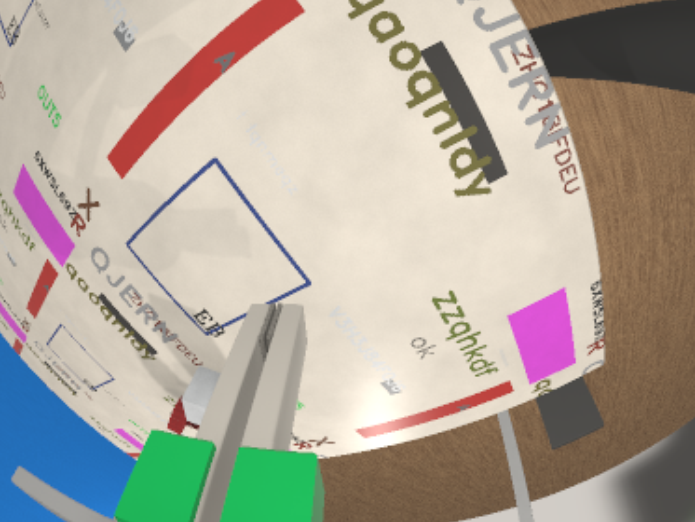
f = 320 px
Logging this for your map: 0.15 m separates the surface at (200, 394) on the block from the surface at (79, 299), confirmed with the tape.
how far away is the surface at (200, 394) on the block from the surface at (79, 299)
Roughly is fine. 0.15 m.
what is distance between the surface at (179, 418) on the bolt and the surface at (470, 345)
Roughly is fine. About 0.26 m.
